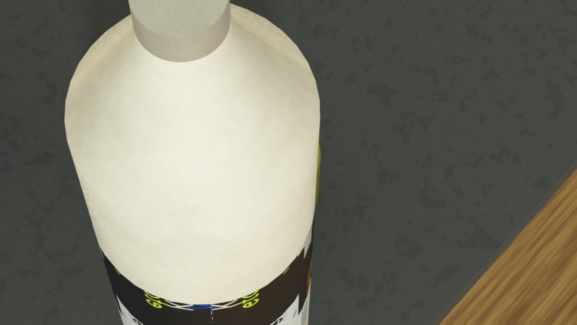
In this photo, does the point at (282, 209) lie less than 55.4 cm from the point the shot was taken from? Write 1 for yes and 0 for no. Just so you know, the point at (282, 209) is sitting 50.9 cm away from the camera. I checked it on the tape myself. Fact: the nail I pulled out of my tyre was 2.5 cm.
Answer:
1
